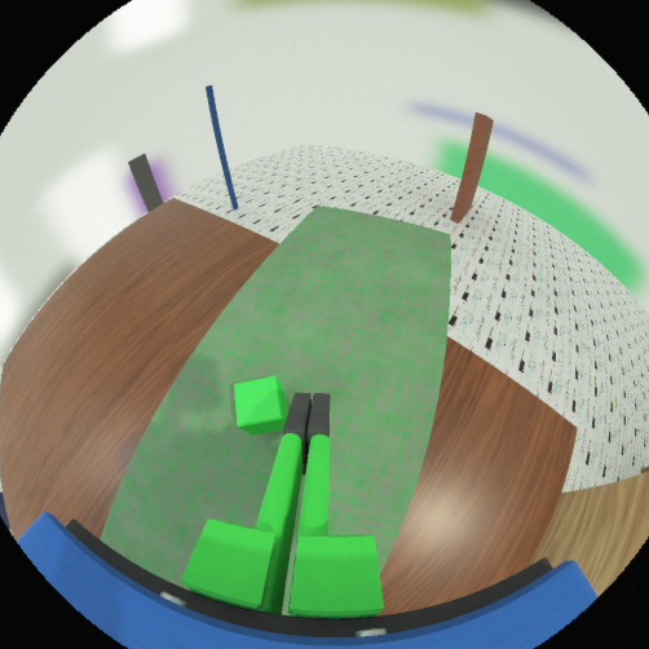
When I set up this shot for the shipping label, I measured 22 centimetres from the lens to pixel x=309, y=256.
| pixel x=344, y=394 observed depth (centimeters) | 14 |
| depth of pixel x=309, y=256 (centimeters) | 22 |
